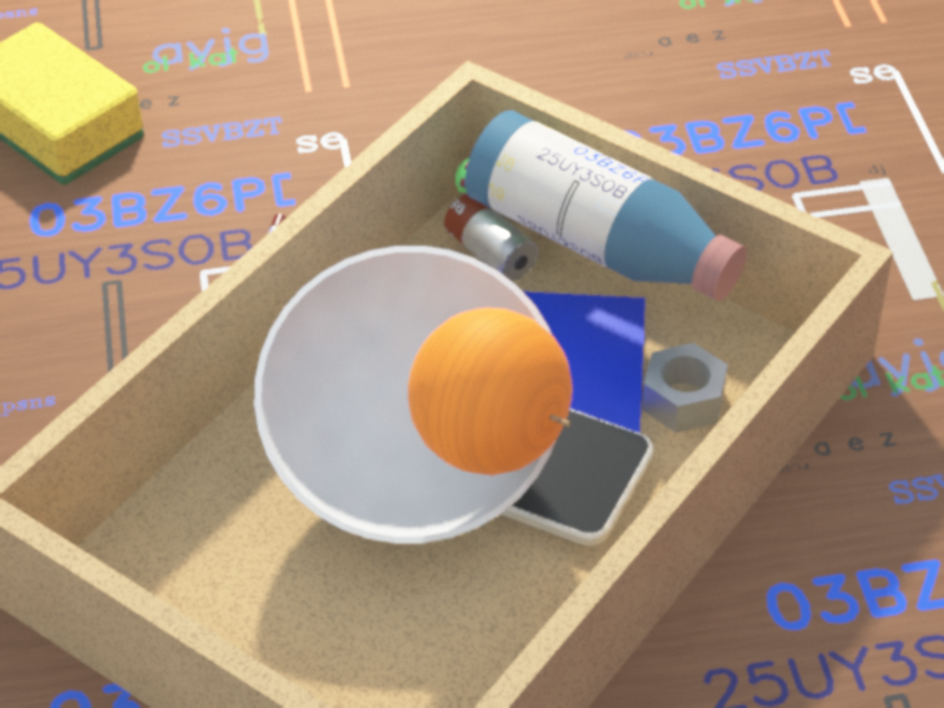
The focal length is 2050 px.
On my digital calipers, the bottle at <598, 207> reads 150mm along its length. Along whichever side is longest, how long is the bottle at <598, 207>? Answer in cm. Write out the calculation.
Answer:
True size = 15.0 cm (from the question)
No estimate is needed, so the answer is 15.0 cm.
